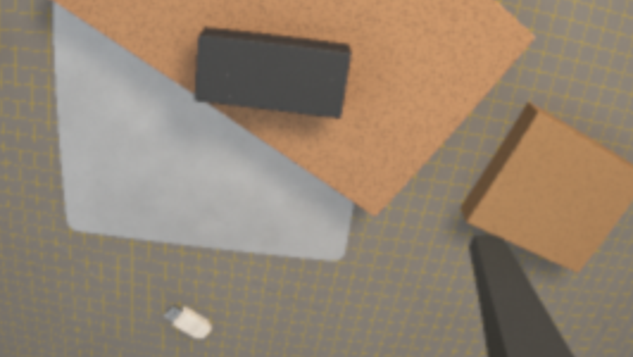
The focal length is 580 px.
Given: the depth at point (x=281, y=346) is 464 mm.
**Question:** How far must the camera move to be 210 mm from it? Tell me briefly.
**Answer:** That comes to 254 mm.

